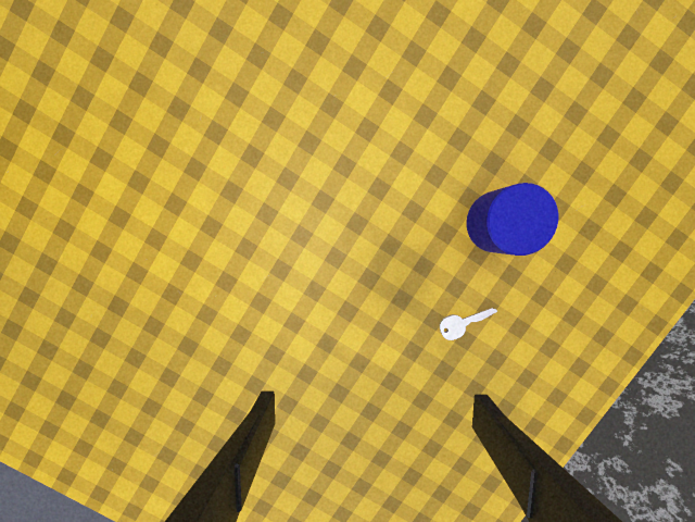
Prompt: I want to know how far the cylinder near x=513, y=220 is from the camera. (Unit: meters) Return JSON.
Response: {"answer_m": 0.168}

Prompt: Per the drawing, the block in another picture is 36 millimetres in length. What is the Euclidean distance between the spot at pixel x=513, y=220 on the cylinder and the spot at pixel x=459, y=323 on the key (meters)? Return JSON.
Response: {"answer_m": 0.087}

